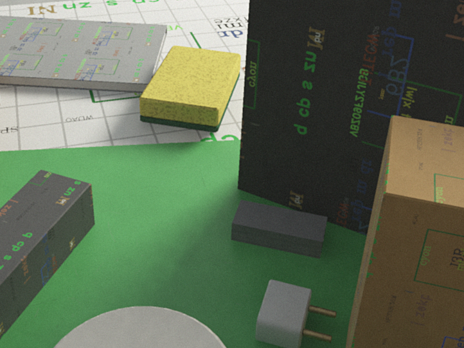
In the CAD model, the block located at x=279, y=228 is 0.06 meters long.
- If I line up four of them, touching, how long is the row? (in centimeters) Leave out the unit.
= 24
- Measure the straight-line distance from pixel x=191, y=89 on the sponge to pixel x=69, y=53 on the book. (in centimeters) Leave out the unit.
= 15
